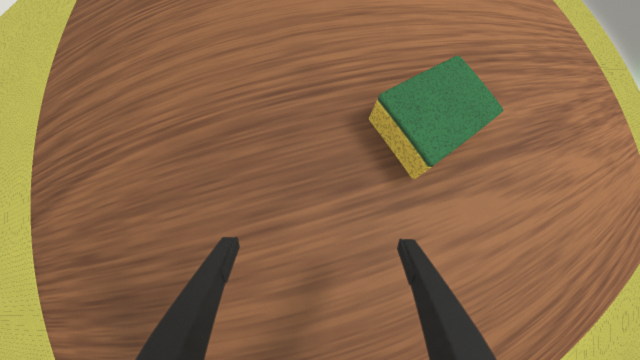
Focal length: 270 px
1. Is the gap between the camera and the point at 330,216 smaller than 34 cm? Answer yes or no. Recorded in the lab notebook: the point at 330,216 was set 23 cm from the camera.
Yes.
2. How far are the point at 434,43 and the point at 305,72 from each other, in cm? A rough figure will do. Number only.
17
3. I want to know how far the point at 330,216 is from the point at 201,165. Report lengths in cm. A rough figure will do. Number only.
13
